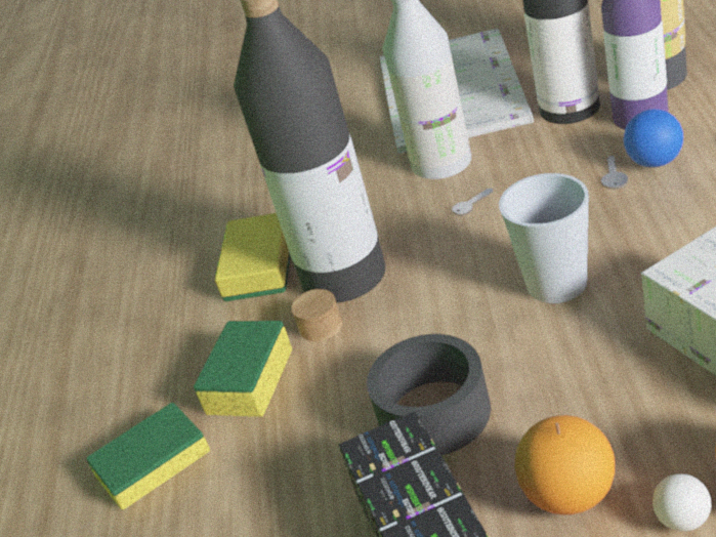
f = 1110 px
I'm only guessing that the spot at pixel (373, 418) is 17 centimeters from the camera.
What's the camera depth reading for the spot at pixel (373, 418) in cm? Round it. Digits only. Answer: 95
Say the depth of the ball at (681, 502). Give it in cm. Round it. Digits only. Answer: 77
